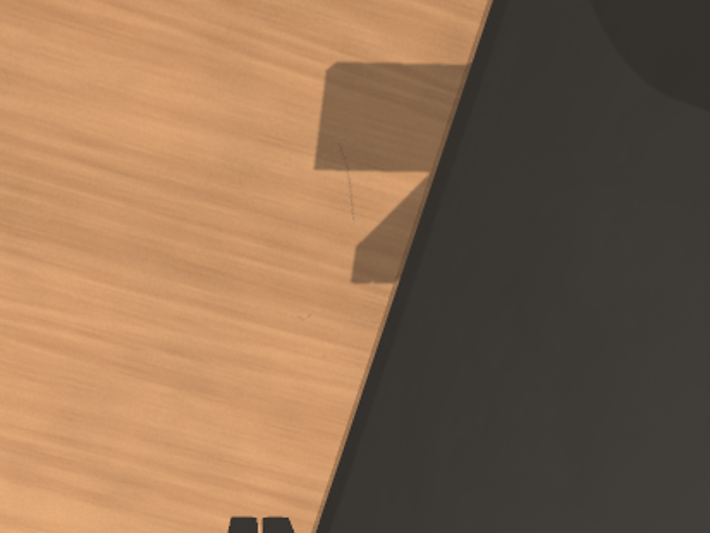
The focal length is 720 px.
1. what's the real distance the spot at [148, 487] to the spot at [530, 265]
Approx. 28.2 cm
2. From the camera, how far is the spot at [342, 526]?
Approx. 62 cm
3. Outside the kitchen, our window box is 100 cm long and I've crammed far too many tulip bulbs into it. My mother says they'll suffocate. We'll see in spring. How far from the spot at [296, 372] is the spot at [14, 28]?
Approx. 13 cm
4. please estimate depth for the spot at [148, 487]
Approx. 21.8 cm
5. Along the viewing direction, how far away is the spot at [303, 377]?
Approx. 22.2 cm
